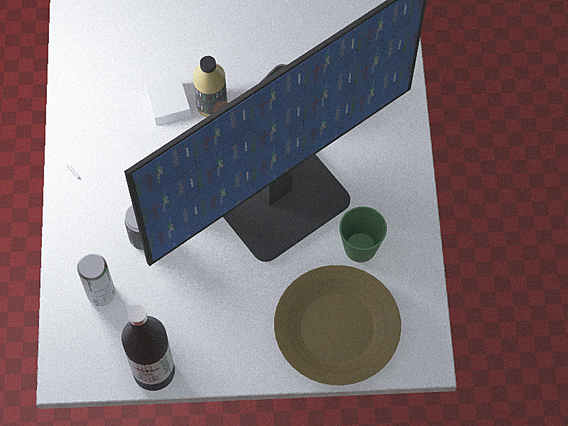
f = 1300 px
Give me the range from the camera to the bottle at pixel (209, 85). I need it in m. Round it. 2.5
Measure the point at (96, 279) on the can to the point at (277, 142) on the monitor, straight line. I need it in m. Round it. 0.4
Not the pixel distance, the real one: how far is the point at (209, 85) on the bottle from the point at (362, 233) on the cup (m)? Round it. 0.4
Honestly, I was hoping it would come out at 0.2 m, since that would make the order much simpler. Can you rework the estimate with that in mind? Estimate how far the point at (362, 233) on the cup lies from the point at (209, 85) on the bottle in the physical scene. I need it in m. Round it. 0.4
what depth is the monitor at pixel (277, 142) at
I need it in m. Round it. 2.2
